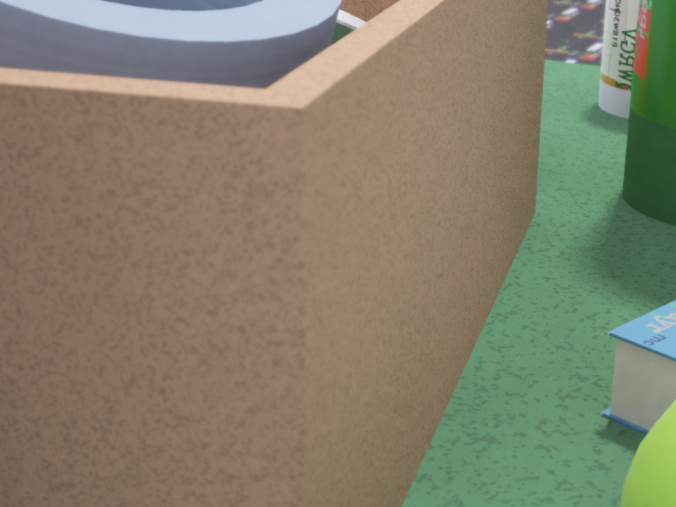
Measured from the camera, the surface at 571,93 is 0.696 m away.
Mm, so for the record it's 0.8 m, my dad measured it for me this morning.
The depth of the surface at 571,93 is 0.8 m.
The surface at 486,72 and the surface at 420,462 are 0.132 m apart.
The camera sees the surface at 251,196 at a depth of 0.232 m.
